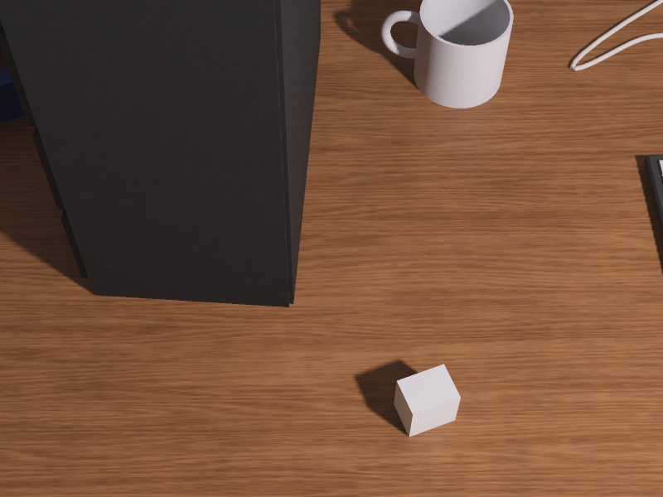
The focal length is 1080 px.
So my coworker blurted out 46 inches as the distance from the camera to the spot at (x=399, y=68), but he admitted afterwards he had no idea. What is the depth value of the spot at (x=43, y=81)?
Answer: 27.8 inches
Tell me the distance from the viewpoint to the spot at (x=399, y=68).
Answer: 42.6 inches
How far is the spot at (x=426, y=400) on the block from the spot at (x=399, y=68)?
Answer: 15.3 inches
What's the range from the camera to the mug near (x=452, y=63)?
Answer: 39.6 inches
